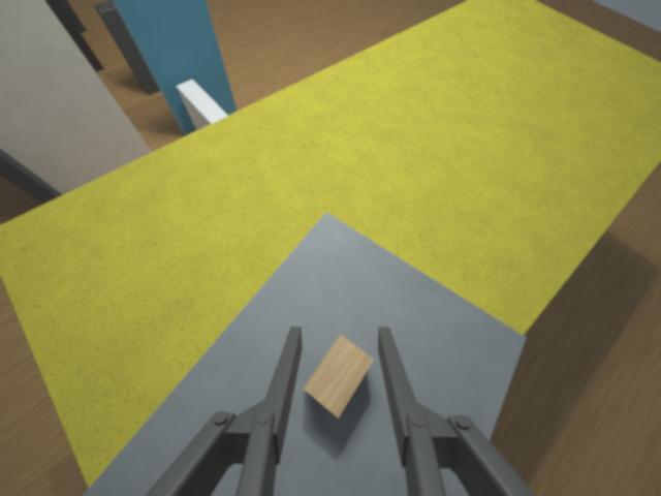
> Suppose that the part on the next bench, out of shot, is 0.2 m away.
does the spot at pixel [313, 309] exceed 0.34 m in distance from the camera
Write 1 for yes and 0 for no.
1
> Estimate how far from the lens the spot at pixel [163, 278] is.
The camera is separated from the spot at pixel [163, 278] by 0.51 m.
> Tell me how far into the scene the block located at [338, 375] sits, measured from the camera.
Measured from the camera, the block located at [338, 375] is 0.39 m away.
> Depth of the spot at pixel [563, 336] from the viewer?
The scene depth at the spot at pixel [563, 336] is 1.36 m.
